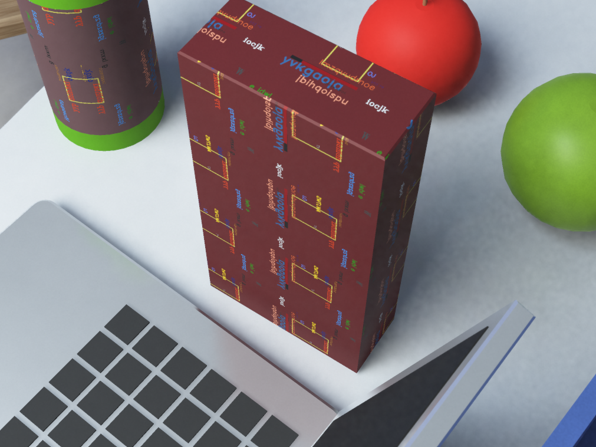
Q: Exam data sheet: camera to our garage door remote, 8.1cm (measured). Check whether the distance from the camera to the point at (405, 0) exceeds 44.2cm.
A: Yes.
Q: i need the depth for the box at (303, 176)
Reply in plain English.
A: Measured from the camera, the box at (303, 176) is 37.7cm away.
